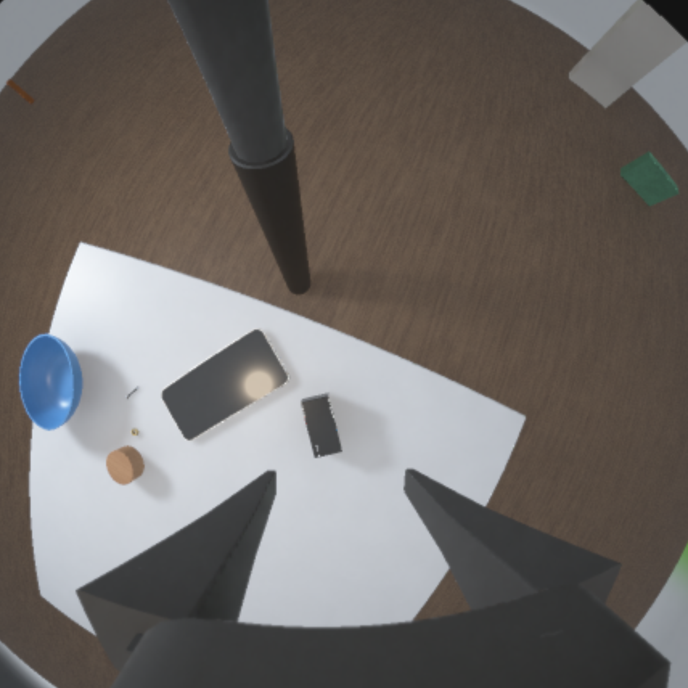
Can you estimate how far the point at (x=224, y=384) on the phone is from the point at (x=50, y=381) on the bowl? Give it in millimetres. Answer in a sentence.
In the real scene, the point at (x=50, y=381) on the bowl and the point at (x=224, y=384) on the phone are separated by 309 millimetres, point to point.
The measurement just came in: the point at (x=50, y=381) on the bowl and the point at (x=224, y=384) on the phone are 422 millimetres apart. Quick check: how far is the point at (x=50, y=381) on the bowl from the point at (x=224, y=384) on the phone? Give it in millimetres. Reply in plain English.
Straight-line distance, the point at (x=50, y=381) on the bowl to the point at (x=224, y=384) on the phone: 422 millimetres.
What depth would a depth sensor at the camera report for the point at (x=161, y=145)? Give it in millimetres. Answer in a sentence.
The camera is separated from the point at (x=161, y=145) by 1568 millimetres.
